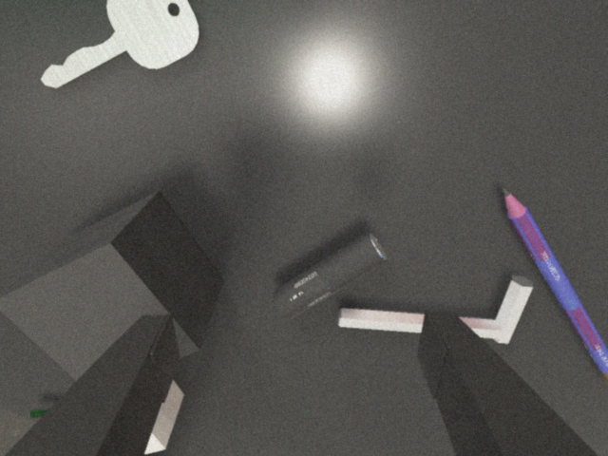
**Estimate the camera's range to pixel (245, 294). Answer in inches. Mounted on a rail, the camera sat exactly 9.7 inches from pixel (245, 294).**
9.7 inches.

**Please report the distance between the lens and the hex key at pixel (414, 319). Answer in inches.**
9.6 inches.

